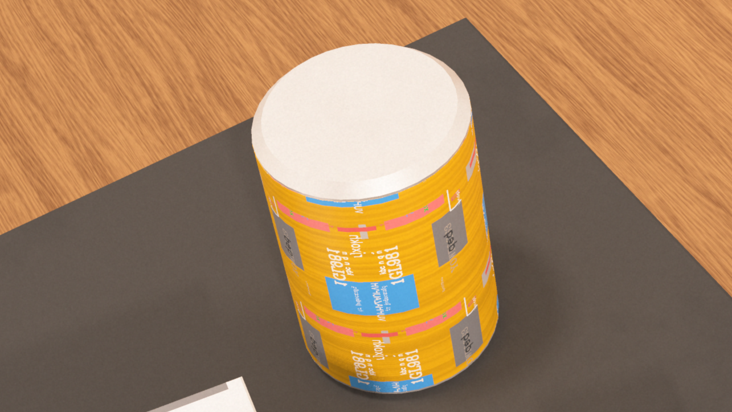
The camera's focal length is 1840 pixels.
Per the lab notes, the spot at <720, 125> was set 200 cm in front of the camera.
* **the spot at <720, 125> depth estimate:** 200 cm
